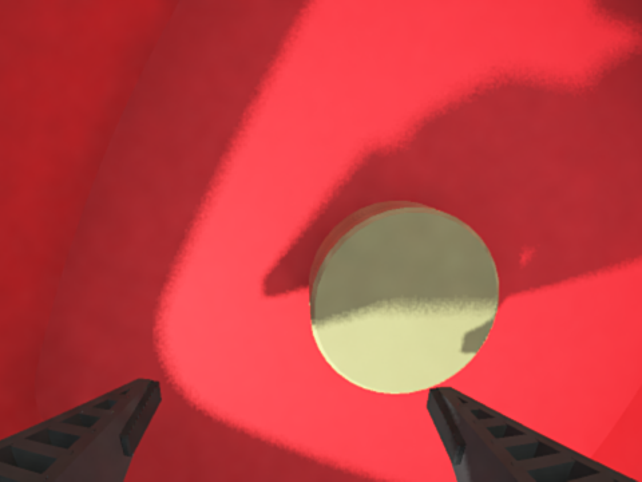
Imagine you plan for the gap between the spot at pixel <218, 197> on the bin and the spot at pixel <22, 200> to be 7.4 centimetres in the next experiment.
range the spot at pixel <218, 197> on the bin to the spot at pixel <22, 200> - 5.8 centimetres.
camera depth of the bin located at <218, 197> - 12.4 centimetres.
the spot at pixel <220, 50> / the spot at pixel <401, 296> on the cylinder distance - 8.9 centimetres.
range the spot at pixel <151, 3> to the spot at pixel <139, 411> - 10.5 centimetres.
